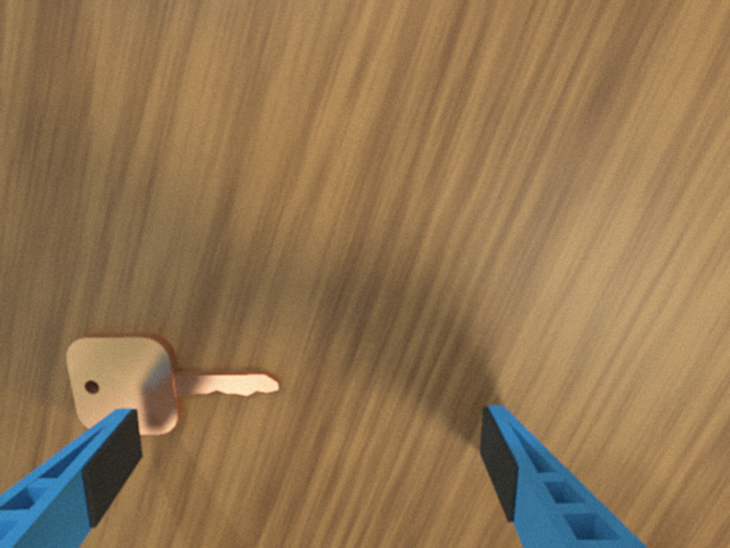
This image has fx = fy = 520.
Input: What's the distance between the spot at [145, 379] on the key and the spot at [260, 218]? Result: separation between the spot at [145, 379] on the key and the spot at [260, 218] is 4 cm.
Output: According to the information above, 4 cm.
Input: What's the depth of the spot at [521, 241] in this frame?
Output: The depth is 9 cm.
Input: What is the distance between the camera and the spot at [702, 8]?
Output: Depth: 8 cm.
